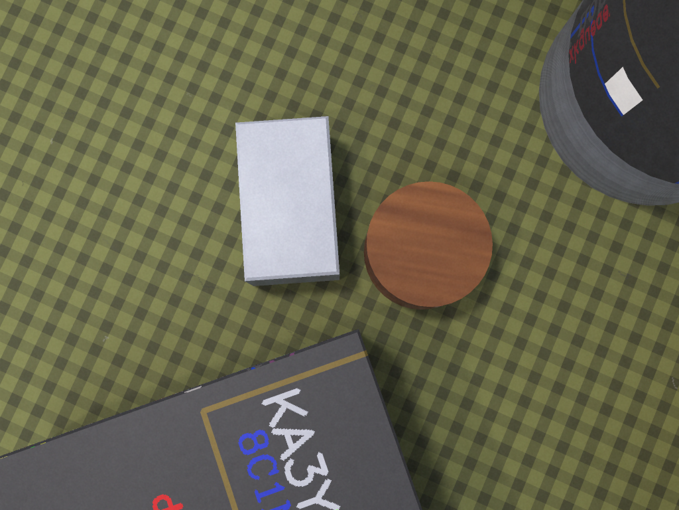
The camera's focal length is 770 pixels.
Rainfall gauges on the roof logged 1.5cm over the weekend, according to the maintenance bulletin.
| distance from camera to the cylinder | 27cm |
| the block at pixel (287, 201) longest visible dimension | 5.8cm |
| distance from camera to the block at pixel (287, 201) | 27.1cm |
